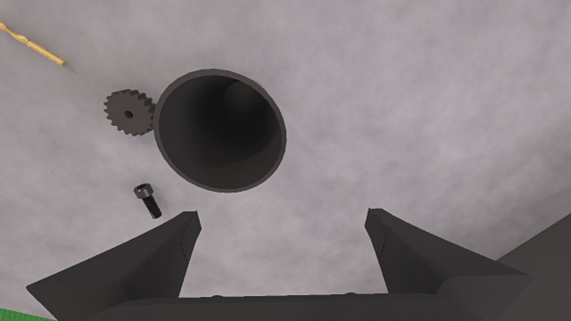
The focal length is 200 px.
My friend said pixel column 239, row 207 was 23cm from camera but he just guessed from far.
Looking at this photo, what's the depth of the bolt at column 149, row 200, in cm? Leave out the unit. 25.5
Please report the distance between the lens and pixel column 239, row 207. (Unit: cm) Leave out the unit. 28.4
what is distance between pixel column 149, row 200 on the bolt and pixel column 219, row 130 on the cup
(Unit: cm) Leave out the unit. 14.9
